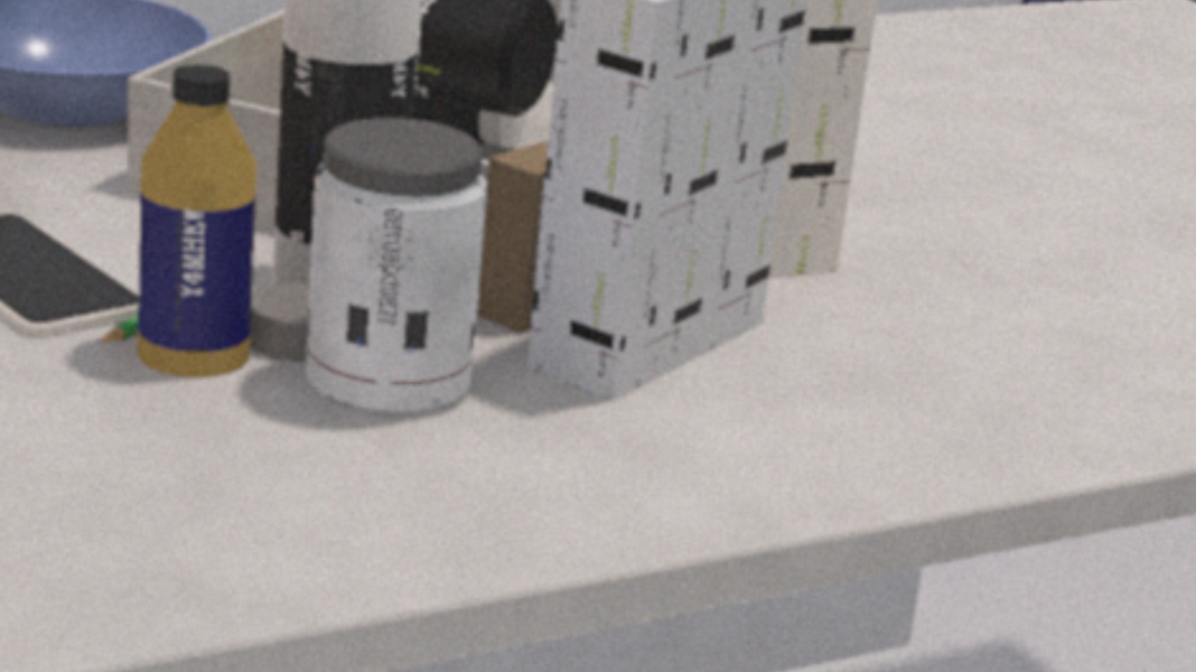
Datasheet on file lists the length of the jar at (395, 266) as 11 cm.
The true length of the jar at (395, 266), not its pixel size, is 11 cm.
